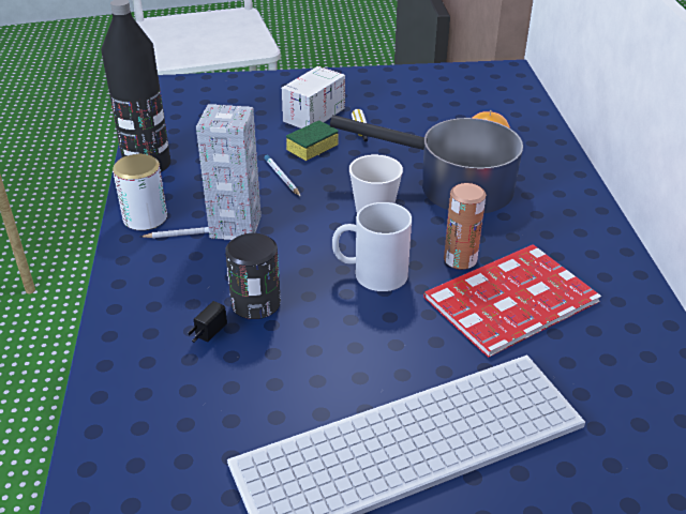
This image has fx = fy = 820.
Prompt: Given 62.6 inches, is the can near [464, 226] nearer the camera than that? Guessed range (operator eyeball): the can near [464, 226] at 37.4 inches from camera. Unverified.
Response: Yes

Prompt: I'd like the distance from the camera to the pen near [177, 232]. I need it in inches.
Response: 53.6 inches

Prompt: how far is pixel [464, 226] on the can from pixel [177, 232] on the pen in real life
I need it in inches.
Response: 18.7 inches

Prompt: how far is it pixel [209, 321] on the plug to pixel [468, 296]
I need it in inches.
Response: 15.2 inches

